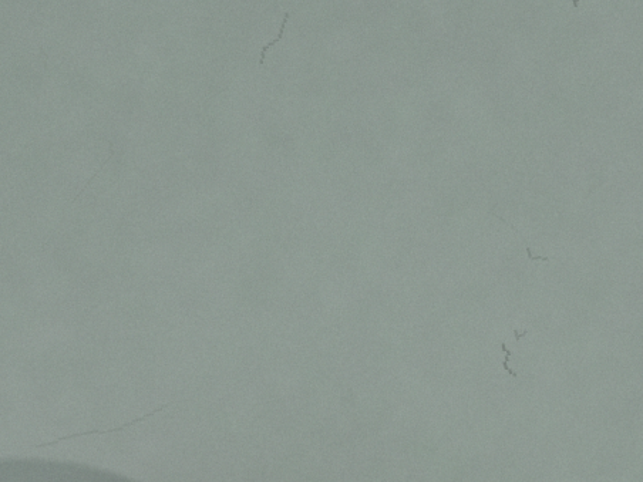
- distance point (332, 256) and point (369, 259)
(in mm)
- 7 mm.
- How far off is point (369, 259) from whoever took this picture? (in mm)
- 786 mm.
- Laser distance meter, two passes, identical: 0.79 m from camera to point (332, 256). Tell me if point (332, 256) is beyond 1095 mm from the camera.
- No.
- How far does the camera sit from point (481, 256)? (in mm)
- 788 mm.
